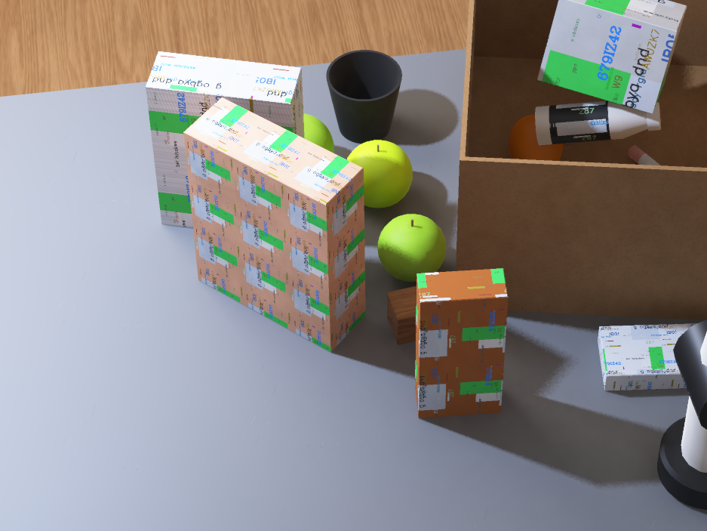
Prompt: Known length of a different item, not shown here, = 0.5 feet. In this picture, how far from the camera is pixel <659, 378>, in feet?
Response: 7 feet

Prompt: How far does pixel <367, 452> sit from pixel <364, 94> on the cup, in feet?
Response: 1.6 feet

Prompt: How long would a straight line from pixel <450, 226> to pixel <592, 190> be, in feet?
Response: 0.9 feet

